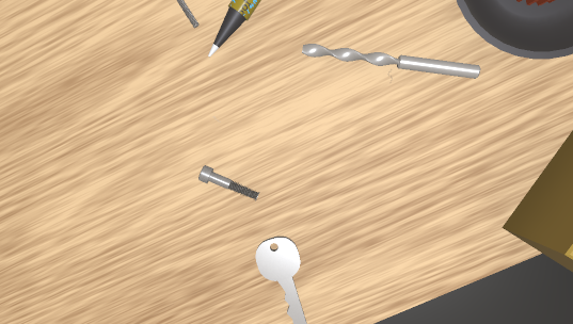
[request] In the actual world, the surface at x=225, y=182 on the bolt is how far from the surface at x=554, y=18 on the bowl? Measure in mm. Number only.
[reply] 159
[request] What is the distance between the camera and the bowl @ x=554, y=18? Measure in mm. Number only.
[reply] 228
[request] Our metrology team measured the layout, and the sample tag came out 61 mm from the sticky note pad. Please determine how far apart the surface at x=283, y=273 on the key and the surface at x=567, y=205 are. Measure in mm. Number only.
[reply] 120
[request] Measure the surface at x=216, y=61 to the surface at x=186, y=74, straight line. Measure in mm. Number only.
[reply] 15
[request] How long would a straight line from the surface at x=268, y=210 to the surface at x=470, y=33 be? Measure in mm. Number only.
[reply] 120
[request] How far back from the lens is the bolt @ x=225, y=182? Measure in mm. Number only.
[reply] 229
